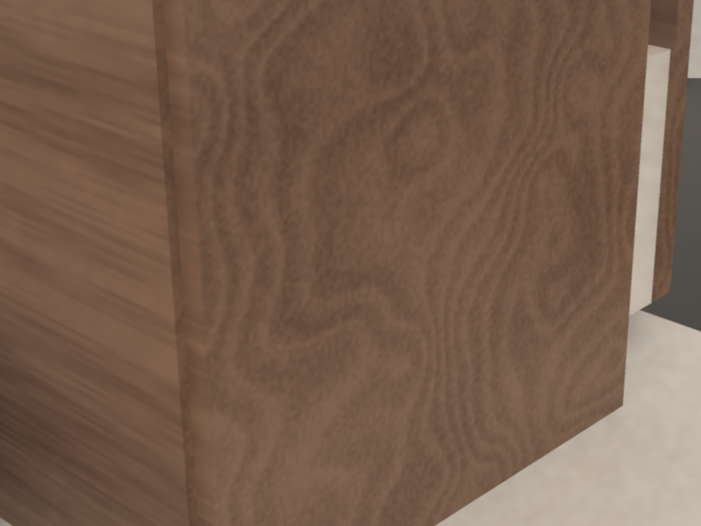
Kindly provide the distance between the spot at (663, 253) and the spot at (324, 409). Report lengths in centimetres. Around 23.9 cm.
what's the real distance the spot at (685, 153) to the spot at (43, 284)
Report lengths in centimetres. Around 318.4 cm.
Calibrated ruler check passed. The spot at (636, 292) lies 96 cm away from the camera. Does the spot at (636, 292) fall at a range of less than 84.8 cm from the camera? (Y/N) N.
